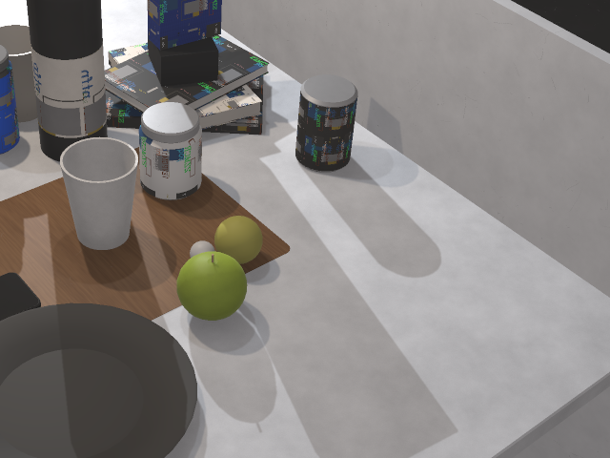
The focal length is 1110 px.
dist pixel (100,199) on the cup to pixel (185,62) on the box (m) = 0.31
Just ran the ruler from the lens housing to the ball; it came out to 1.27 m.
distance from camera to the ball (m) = 1.27
